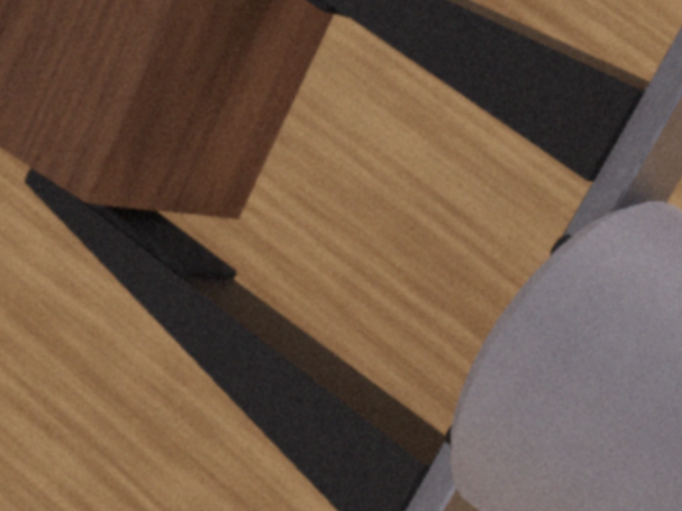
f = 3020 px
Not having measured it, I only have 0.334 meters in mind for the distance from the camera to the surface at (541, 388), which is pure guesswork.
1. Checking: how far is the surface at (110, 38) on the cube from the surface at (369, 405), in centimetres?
Approximately 7.5 cm.
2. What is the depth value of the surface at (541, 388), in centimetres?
Approximately 45.5 cm.
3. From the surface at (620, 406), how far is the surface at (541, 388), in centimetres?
Approximately 1.3 cm.
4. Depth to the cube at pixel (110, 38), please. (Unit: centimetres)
Approximately 50.6 cm.
